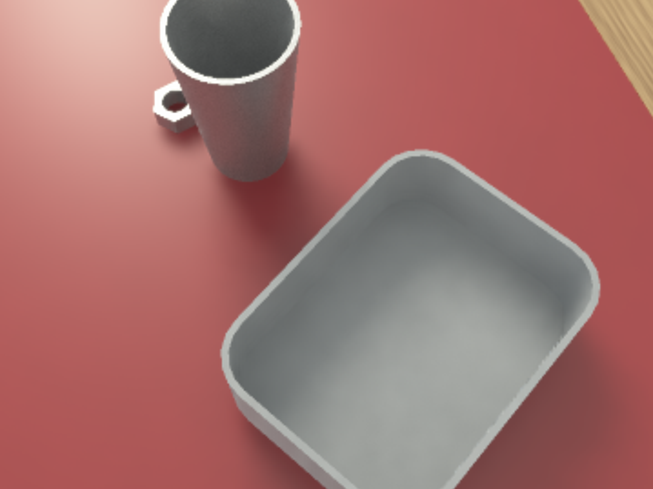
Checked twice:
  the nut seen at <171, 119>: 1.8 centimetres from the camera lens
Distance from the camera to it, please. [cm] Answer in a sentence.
About 48.9 centimetres, going by the photo. Is 1.8 centimetres a typo?

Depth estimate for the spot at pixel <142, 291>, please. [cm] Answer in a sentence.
I'd say 45.5 centimetres.

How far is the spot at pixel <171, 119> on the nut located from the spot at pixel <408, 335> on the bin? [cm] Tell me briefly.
About 19.3 centimetres apart.

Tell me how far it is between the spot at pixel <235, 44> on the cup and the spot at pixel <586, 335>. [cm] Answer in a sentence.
It's about 25.1 centimetres.

